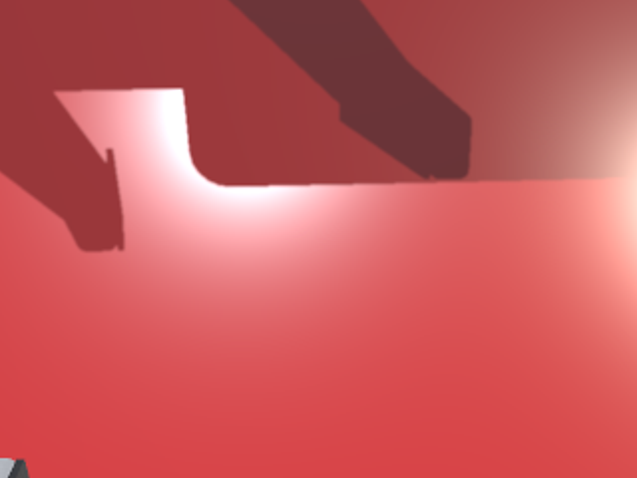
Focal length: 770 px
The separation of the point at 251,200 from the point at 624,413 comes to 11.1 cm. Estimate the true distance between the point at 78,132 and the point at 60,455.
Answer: 8.9 cm.
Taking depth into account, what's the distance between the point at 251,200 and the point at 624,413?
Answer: 11.1 cm.
